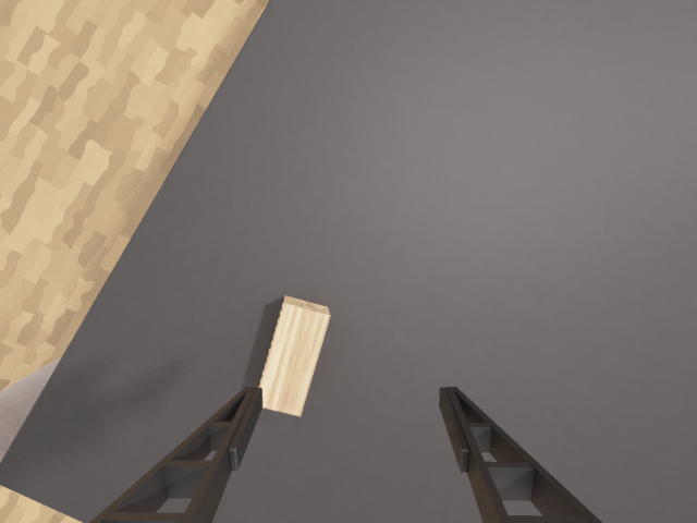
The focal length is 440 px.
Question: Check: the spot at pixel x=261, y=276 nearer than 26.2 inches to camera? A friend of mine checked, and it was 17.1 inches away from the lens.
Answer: yes

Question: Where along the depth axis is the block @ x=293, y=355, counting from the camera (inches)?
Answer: 15.8

